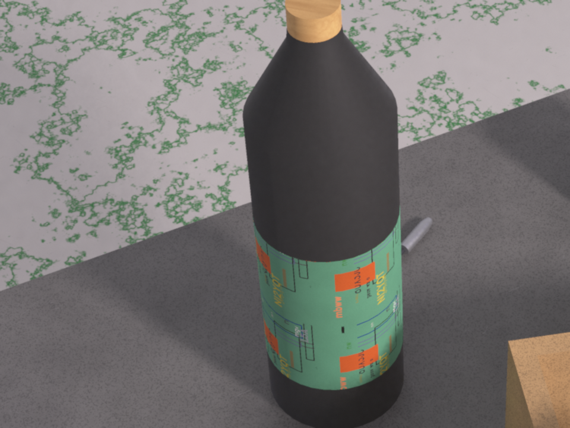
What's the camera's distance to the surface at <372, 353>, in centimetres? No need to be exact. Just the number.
113
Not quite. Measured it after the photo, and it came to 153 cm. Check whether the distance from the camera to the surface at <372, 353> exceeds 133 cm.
Yes.
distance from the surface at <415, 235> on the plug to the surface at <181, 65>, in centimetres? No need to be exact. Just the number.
188
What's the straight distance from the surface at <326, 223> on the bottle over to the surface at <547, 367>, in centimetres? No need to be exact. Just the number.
21
